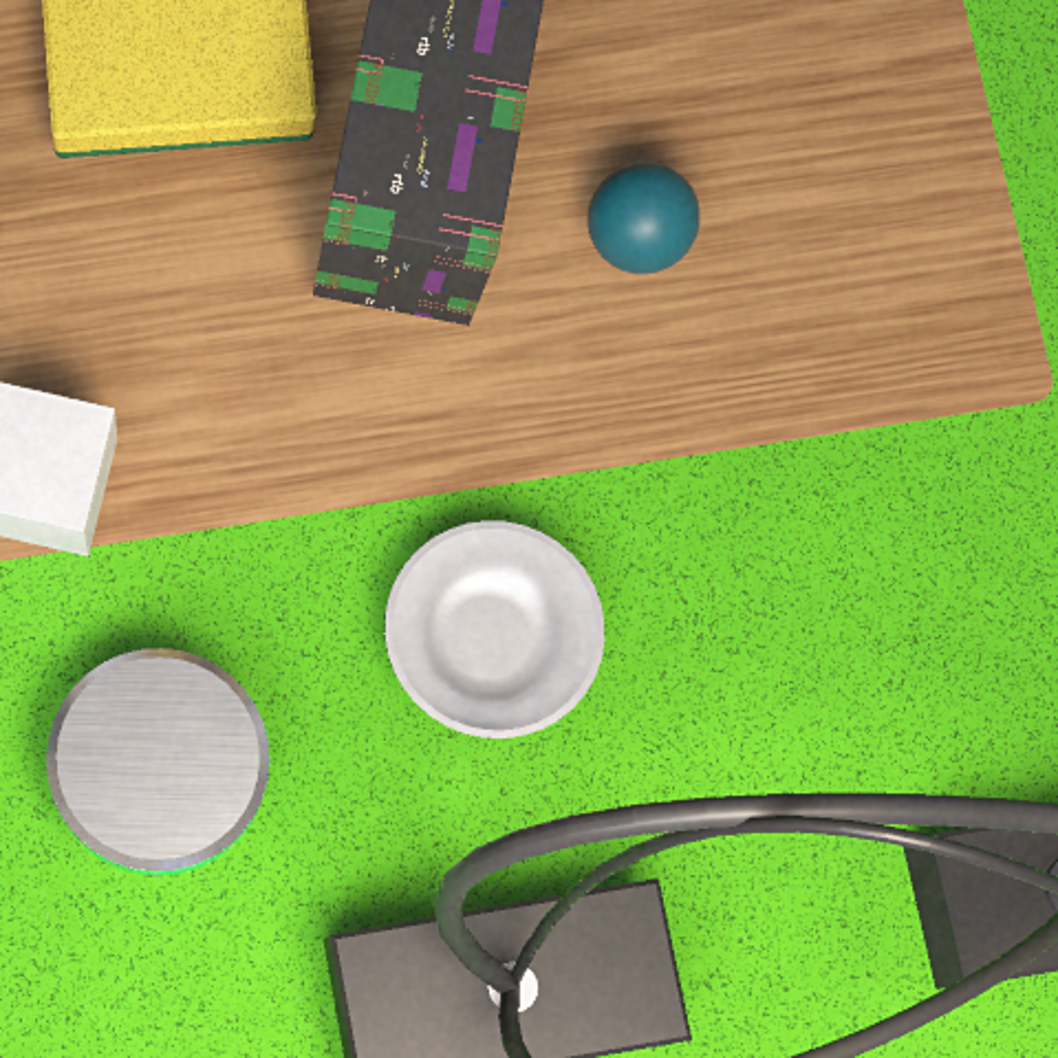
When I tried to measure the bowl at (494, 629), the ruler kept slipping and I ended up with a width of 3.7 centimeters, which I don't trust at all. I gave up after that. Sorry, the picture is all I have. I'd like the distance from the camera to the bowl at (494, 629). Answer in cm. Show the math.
True size: about 8.4 cm
Edge pixels: (386, 629), (602, 629)
Size in pixels = 602 - 386 = 216 px
Focal length: about 2440 px
Distance from the camera = focal length * true size / size in pixels = 2440 * 8.4 / 216 = 94.9 cm
